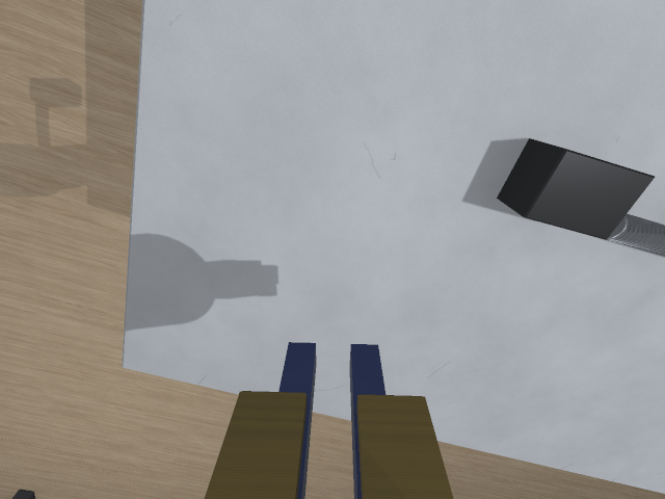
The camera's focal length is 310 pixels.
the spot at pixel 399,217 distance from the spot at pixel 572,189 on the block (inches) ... 3
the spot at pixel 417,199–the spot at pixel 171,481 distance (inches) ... 82
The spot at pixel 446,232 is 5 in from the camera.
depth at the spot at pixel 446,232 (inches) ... 5
